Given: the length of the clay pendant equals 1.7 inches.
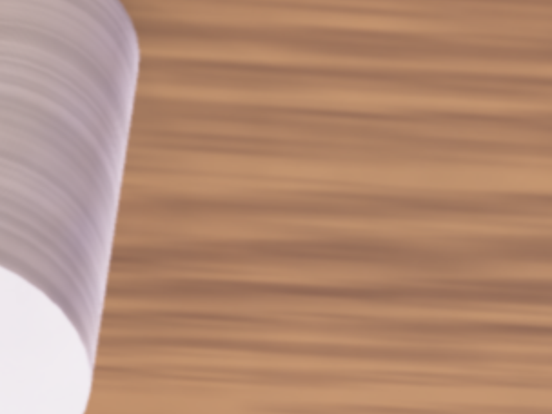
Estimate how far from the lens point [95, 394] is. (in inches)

8.3

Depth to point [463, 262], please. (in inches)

7.7

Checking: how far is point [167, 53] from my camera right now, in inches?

6.6

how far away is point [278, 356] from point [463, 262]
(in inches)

1.6

